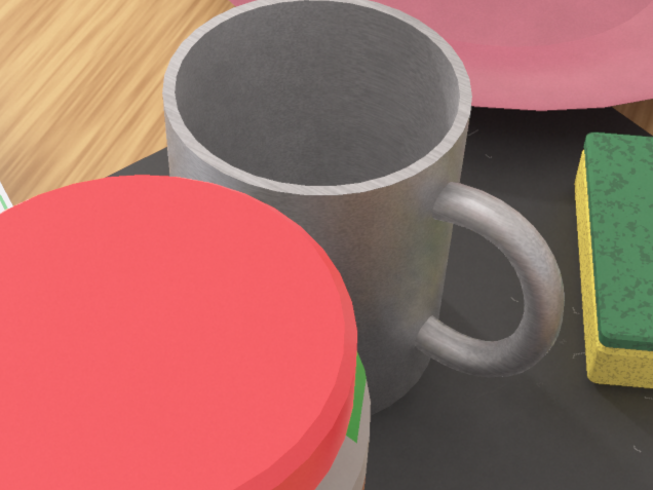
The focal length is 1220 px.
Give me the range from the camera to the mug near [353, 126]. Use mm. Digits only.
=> 359
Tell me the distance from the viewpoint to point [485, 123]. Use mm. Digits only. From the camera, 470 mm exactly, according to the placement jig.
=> 470
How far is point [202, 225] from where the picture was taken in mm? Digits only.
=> 210
